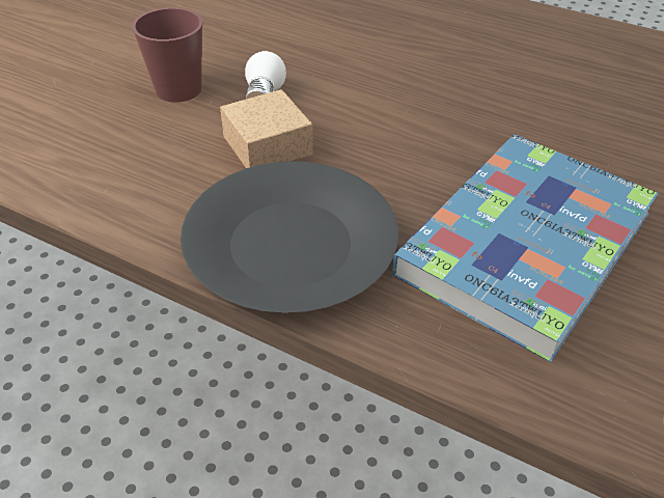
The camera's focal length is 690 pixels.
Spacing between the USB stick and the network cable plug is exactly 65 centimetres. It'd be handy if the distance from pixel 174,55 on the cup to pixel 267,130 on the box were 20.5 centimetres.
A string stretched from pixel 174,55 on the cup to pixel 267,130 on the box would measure 13.5 centimetres.
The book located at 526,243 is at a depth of 55 centimetres.
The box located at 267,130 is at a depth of 63.2 centimetres.
